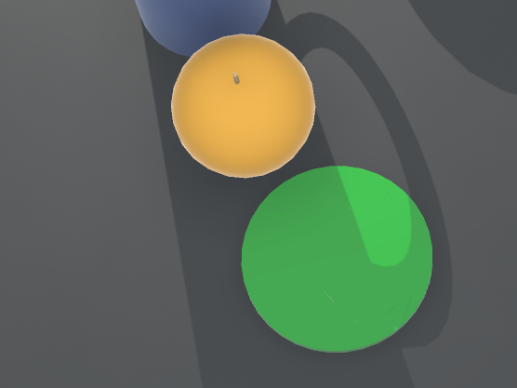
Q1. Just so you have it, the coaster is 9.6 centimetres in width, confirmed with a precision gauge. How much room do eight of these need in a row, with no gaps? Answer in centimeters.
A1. 76.8 centimetres

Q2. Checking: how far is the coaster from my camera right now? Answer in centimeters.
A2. ~100.9 centimetres

